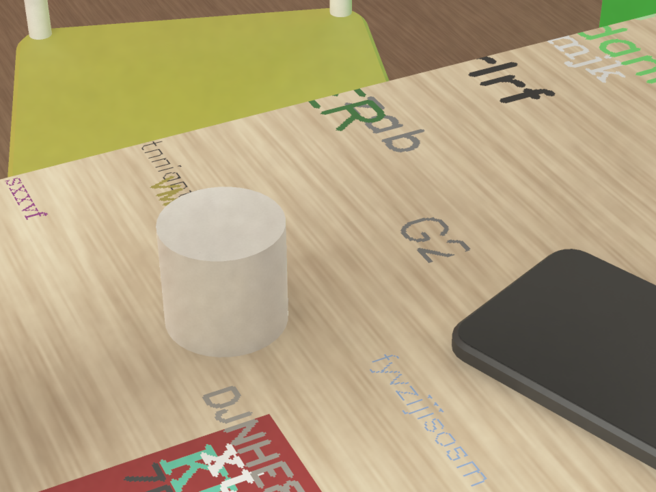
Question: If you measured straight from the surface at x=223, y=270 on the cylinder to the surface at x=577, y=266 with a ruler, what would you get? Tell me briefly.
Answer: Around 136 mm, point to point.

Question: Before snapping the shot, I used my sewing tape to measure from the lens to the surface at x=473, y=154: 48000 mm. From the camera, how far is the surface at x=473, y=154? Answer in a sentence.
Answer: 48000 mm can't be right. It looks like about 585 mm.

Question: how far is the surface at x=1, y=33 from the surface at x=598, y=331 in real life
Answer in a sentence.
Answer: They're about 2395 mm apart.

